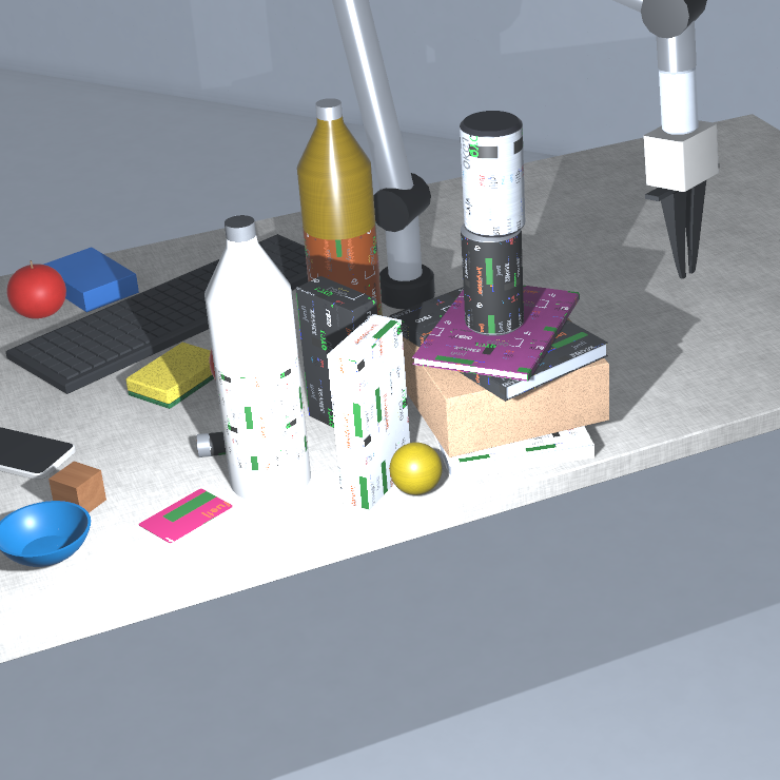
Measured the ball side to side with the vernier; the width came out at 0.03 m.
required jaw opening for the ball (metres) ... 0.03
